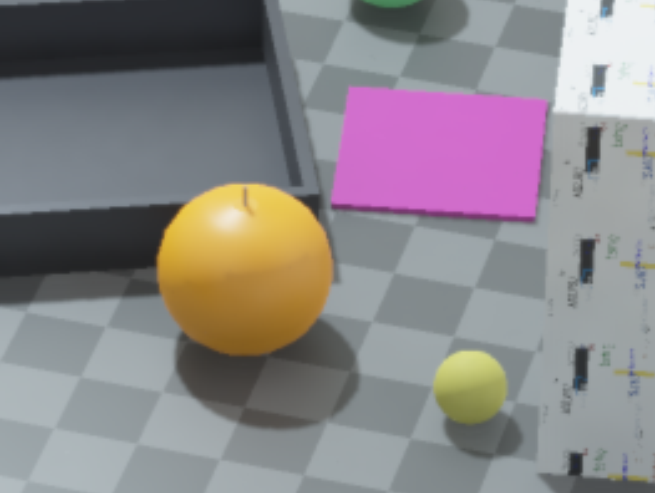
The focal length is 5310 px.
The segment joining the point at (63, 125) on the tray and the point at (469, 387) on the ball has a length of 0.3 meters.
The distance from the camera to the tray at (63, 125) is 2.6 meters.
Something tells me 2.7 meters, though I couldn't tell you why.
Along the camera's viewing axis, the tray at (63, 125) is 2.6 meters out.
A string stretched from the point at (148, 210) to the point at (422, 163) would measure 0.16 meters.
